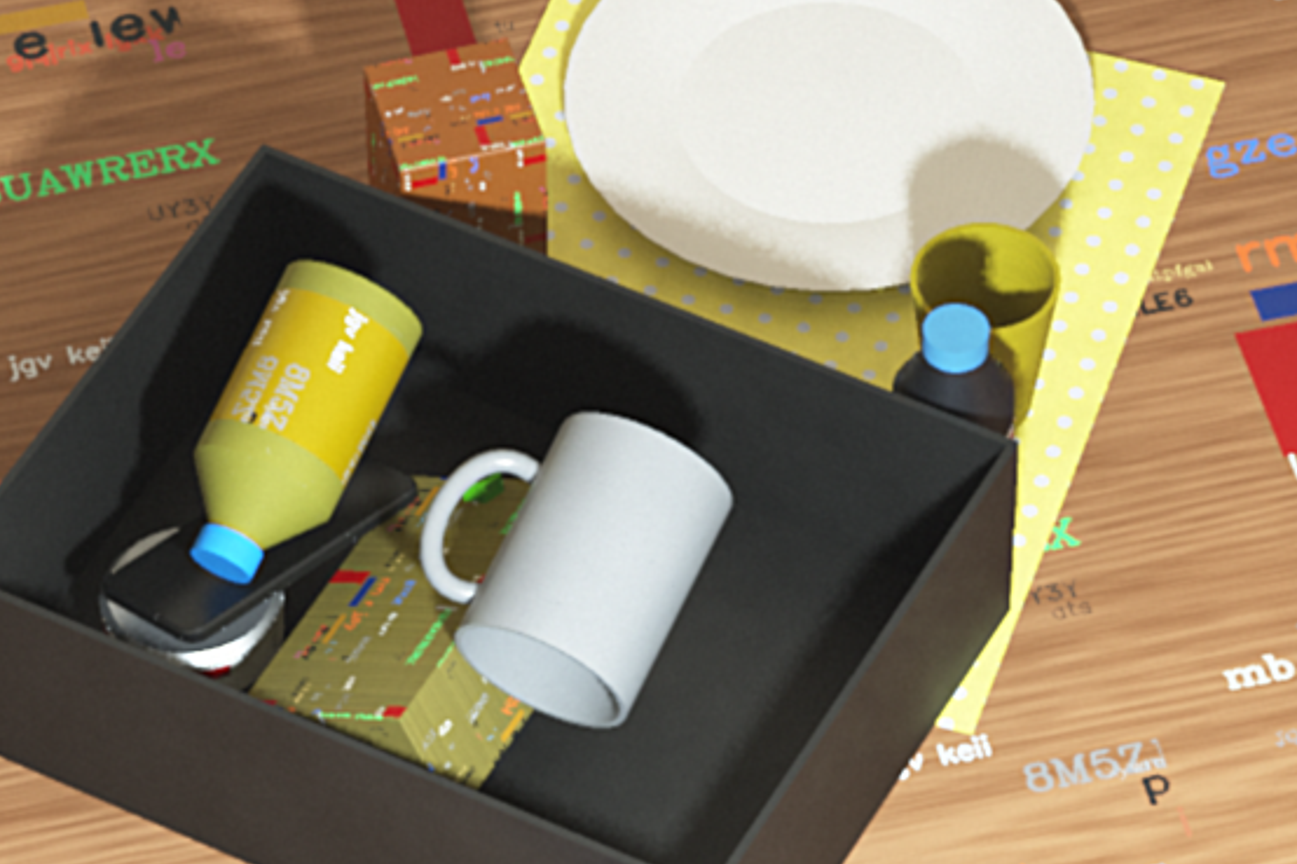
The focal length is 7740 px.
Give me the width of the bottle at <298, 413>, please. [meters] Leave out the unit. 0.07
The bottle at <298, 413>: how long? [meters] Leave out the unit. 0.15
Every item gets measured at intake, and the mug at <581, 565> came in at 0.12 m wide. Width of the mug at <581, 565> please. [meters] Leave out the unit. 0.12
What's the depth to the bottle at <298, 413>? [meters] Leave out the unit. 3.47
